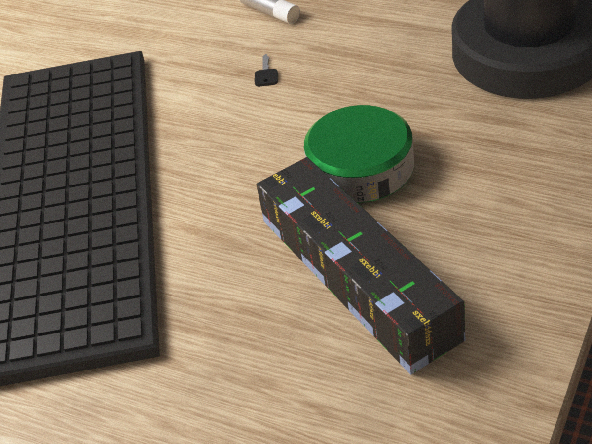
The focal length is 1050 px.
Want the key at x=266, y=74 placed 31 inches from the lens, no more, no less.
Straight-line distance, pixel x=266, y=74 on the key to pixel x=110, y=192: 7.7 inches.
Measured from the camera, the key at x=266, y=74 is 37.1 inches away.
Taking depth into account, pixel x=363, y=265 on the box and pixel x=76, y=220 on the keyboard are 9.5 inches apart.
